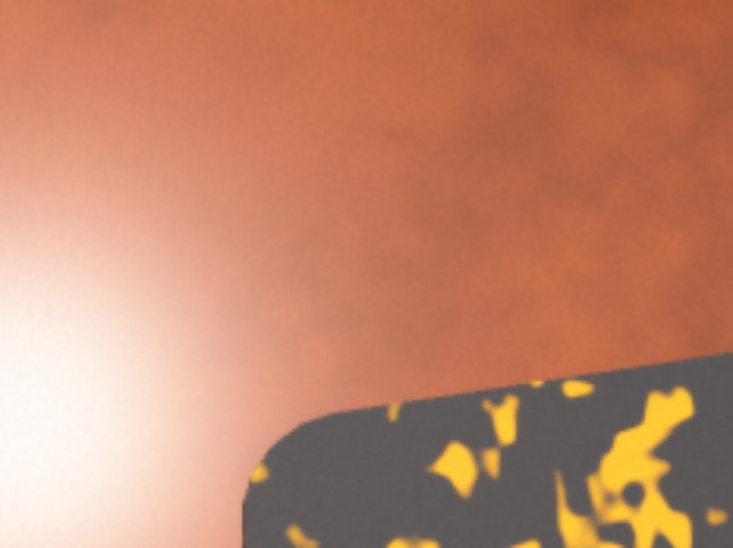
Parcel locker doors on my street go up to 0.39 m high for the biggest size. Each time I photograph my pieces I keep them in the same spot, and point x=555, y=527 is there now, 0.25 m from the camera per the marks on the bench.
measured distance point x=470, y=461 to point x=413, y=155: 0.06 m
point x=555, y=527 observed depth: 0.25 m
